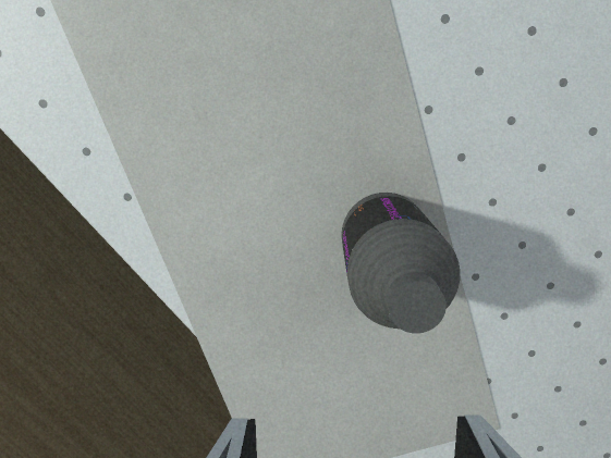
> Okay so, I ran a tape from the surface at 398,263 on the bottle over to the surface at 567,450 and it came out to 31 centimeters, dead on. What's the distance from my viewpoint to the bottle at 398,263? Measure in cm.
27 centimetres.
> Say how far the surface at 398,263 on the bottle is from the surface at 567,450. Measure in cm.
31 centimetres.
